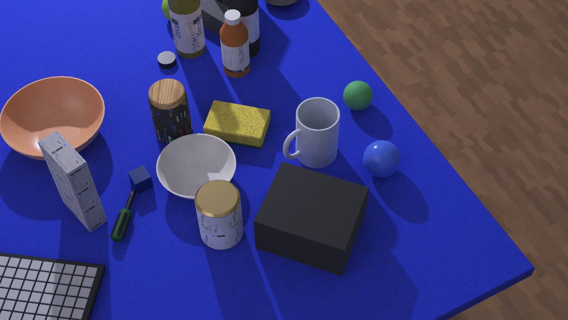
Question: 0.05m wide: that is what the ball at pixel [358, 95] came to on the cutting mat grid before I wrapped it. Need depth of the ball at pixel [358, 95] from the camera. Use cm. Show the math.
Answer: Real span = 5.0 cm (from the question)
Edges: (343, 95), (372, 95)
Span in pixels = 372 − 343 = 29 px
Focal length ≈ 770 px
Depth = focal length × real span / span in pixels = 770 × 5.0 / 29 = 132.8 cm
